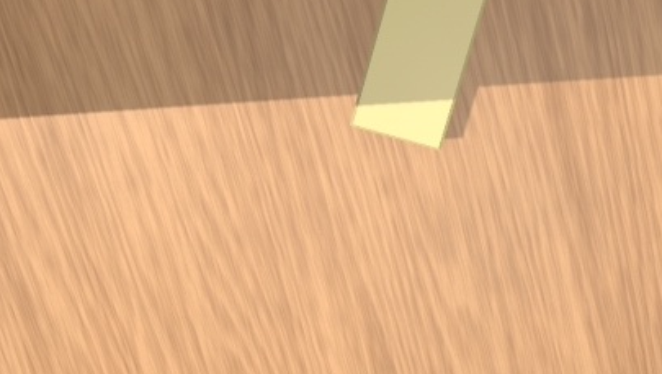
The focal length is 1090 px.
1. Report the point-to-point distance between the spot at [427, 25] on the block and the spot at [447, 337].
Approximately 12.1 cm.
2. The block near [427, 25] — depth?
Approximately 35.5 cm.
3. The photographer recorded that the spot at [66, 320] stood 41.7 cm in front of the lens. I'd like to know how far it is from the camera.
41.7 cm.
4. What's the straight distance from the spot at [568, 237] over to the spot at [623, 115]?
Approximately 4.9 cm.
